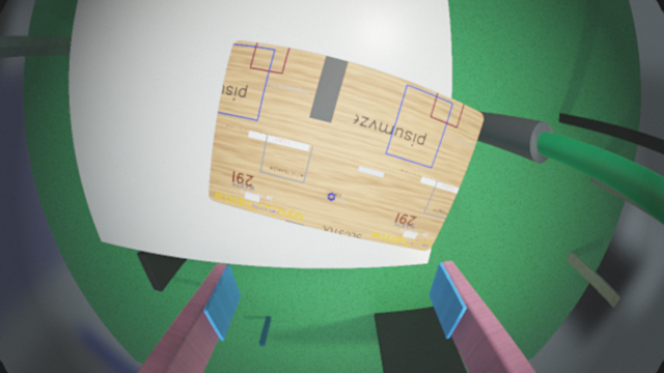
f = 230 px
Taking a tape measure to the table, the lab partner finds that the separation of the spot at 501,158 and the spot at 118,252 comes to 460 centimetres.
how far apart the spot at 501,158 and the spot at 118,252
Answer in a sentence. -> The stated value is 460 centimetres.
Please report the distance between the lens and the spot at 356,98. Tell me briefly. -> 44.7 centimetres.
